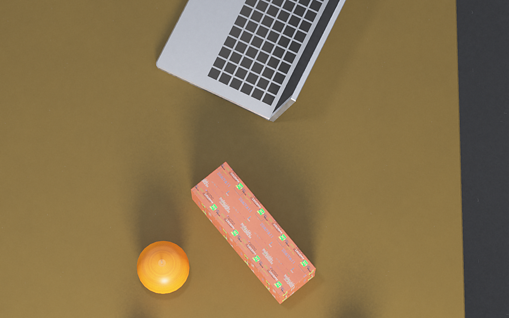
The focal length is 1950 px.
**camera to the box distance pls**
9.7 ft

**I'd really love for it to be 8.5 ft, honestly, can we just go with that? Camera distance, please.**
9.7 ft

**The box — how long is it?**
0.7 ft

